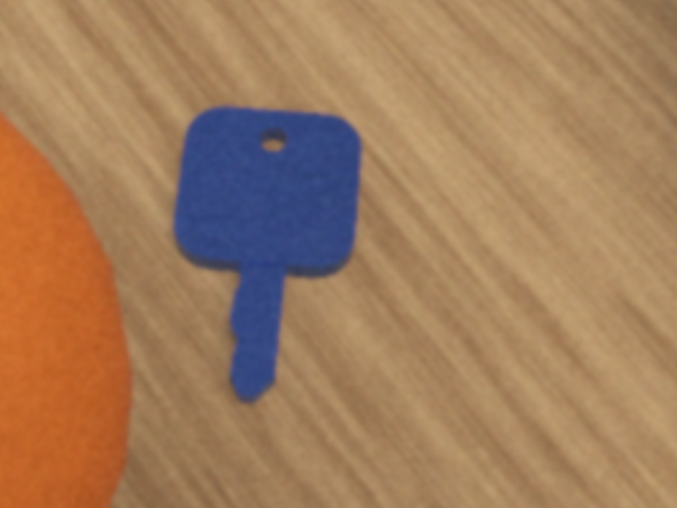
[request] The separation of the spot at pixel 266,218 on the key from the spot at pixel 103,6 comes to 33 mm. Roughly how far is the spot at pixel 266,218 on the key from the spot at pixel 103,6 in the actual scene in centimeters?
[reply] From the spot at pixel 266,218 on the key to the spot at pixel 103,6 it is 3.3 centimetres.
